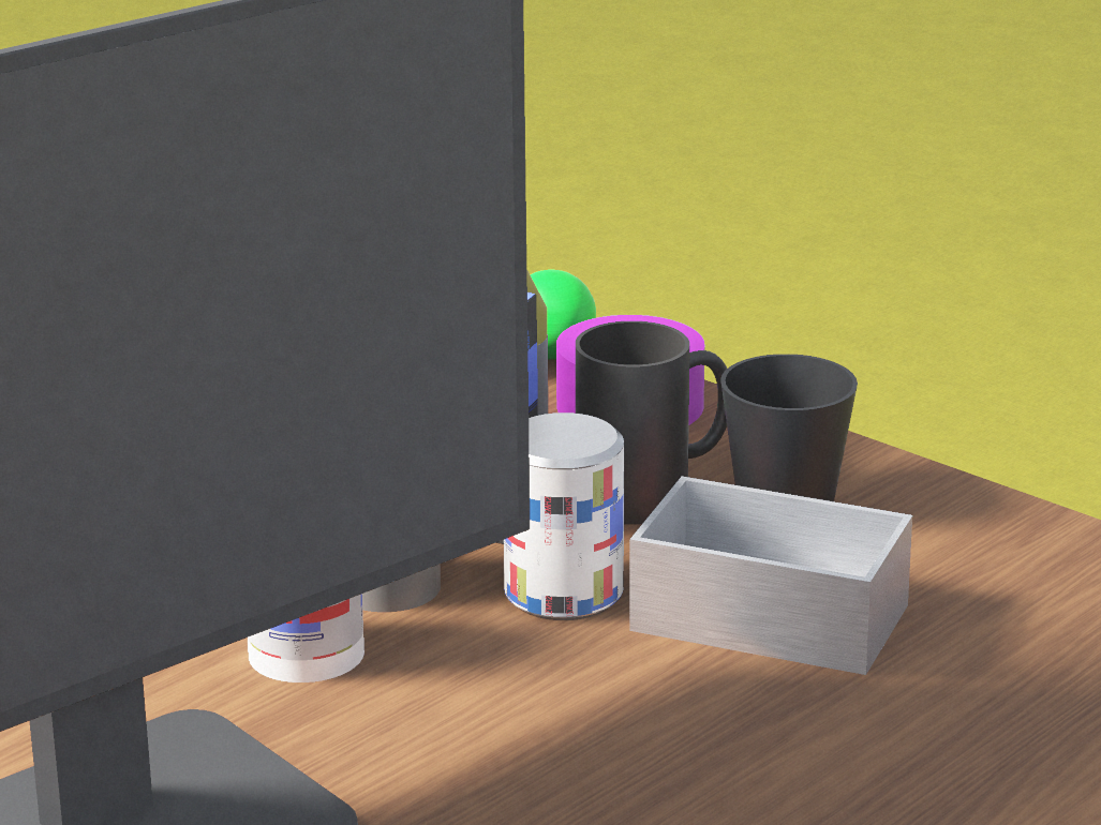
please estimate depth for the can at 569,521 1.73 m.
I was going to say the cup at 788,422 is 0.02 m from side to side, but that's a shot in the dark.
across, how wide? 0.08 m.
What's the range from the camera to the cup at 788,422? 1.83 m.
